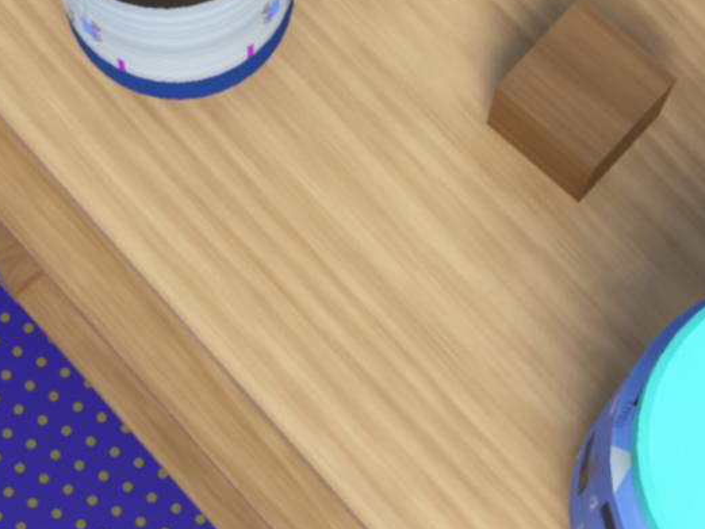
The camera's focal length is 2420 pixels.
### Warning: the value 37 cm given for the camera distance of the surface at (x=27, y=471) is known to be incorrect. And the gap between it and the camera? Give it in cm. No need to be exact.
106

